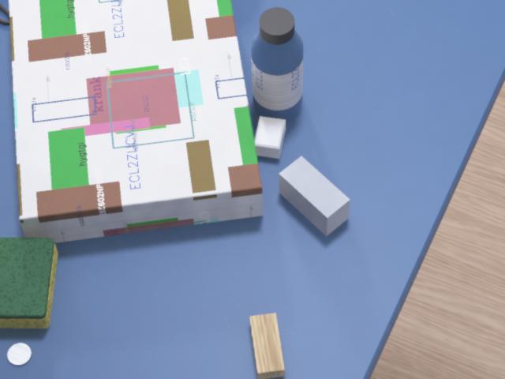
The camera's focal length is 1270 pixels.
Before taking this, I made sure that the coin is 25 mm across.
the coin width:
25 mm
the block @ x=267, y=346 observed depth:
1353 mm
